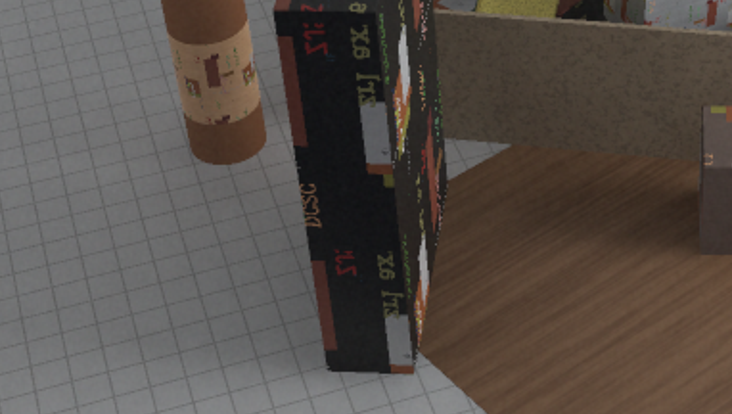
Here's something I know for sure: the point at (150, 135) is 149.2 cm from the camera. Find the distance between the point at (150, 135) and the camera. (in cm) 149.2 cm
